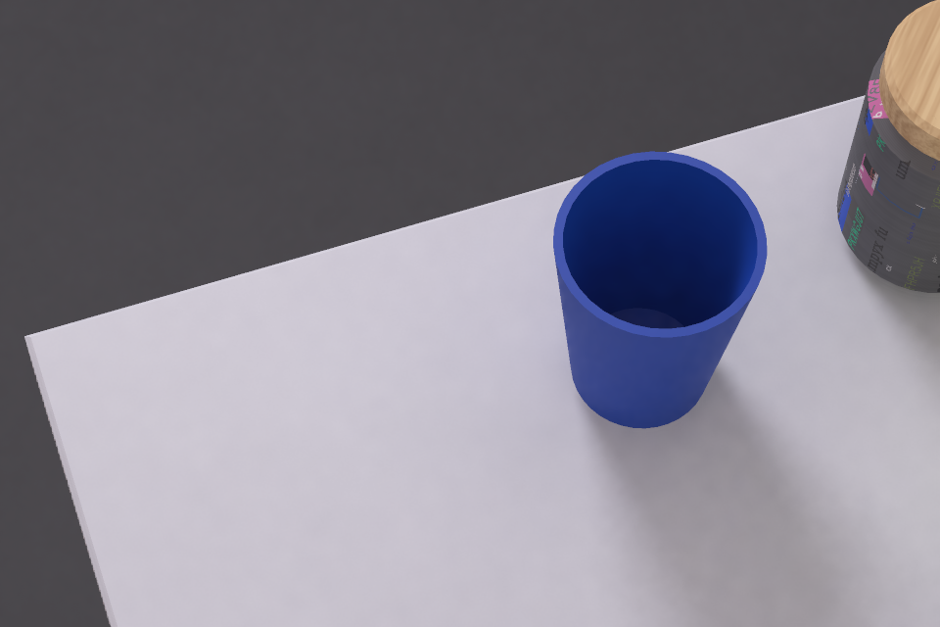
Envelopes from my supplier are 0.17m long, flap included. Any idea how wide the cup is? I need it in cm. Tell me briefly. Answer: Width-wise, the cup comes in at 6.2 centimeters.
